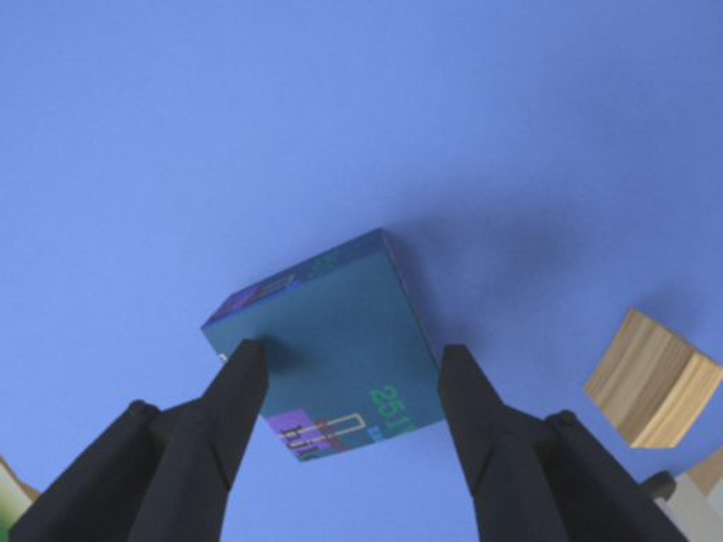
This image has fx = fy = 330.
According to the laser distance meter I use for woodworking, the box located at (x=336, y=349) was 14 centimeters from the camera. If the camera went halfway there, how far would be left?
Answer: 7 centimeters
